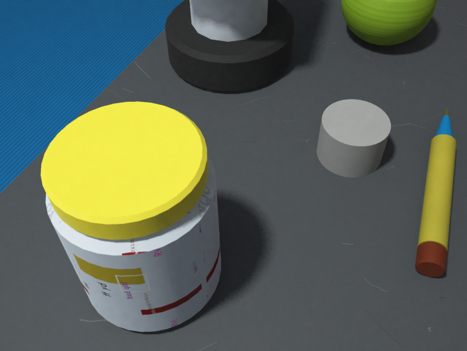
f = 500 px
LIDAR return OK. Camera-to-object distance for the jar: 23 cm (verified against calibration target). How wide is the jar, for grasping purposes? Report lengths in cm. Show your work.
Distance from the camera = 23.0 cm (given)
Edge pixels: (56, 232), (217, 201)
Apparent span = sqrt((217 - 56)^2 + (232 - 201)^2) = 164 px
Physical span = distance from the camera * apparent span / focal length = 23.0 * 164 / 500 = 7.5 cm
